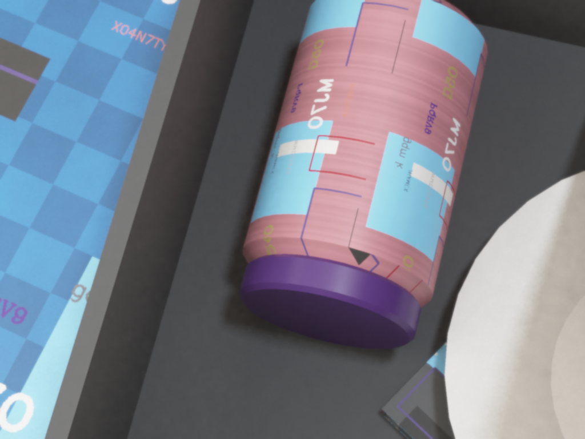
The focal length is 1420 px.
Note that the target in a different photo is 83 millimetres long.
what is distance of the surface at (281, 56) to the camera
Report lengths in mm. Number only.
667
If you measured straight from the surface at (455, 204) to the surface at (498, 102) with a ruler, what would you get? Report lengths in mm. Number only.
55
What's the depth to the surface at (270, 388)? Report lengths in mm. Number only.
615
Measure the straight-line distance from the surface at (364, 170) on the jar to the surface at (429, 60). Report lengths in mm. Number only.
57
